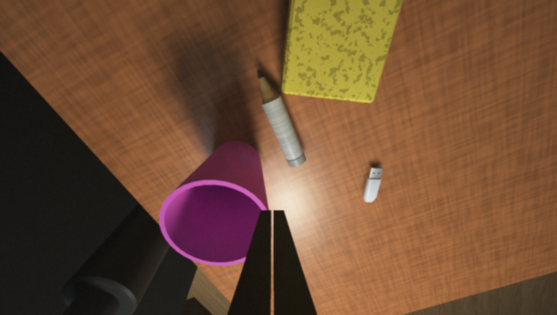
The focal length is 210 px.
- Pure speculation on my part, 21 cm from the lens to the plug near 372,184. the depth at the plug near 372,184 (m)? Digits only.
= 0.226
